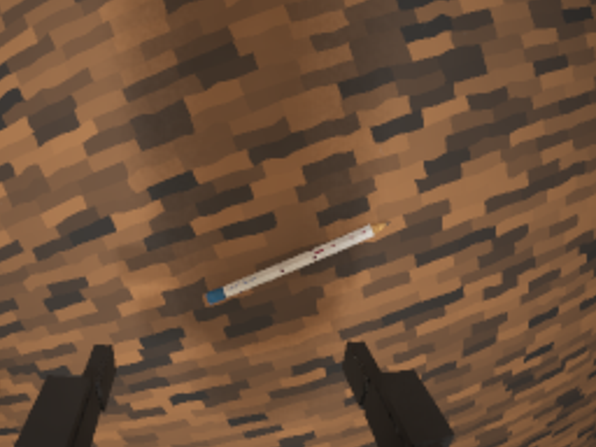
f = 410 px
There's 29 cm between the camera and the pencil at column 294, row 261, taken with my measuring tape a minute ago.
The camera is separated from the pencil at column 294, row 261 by 29 cm.
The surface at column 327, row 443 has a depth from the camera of 38 cm.
